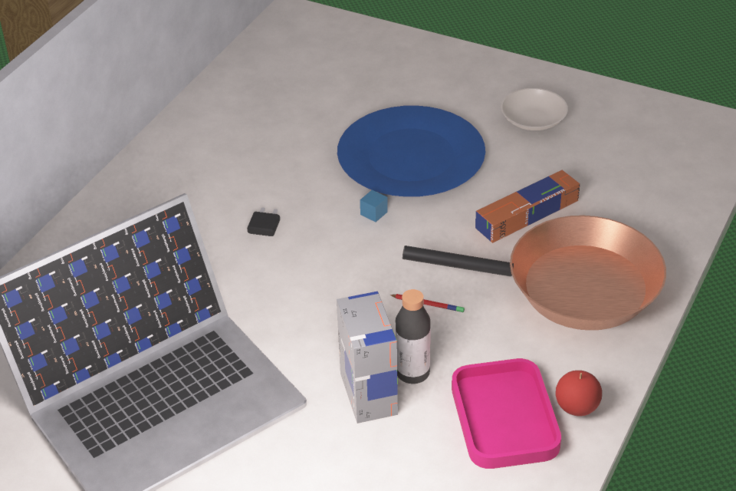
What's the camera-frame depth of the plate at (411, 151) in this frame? 244 centimetres.
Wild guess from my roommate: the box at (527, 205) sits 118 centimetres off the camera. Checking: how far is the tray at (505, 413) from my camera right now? 198 centimetres.
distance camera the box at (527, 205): 227 centimetres.
